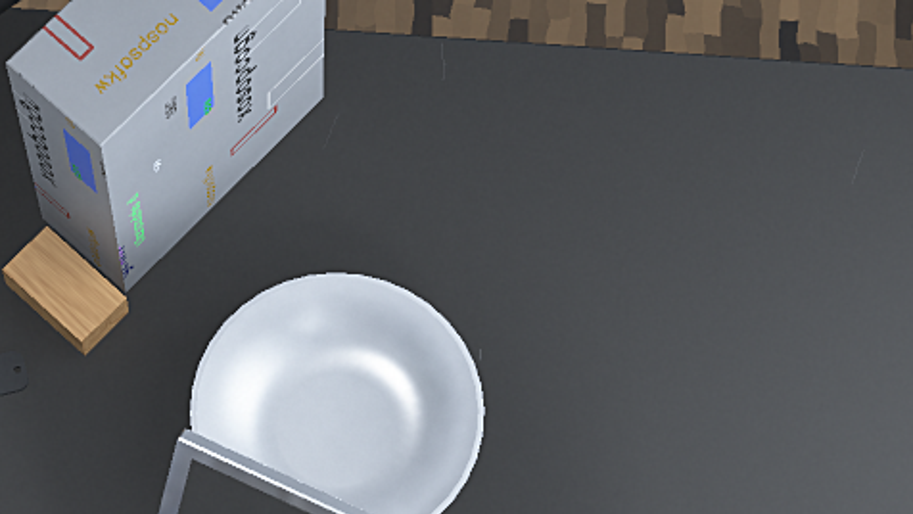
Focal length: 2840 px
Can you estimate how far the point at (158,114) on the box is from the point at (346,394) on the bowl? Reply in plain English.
About 0.7 ft, straight-line.
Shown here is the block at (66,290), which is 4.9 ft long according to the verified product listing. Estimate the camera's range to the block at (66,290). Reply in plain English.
About 4.9 ft.
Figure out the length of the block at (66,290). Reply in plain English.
That 4.9 ft doesn't fit this picture. I'd estimate 0.2 ft.
